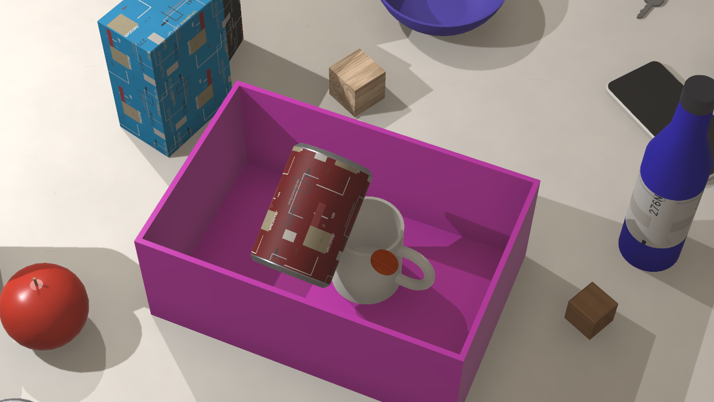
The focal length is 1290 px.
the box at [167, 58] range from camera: 1.217 m
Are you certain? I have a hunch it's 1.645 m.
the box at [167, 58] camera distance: 1.217 m
